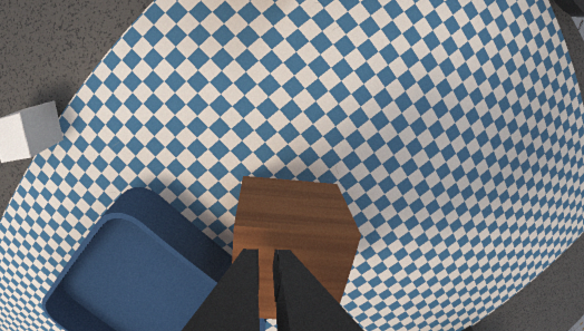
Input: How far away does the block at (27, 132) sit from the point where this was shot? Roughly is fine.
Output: around 12 cm
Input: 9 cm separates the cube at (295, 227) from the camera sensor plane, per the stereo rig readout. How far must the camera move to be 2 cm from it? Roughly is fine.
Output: 7 cm
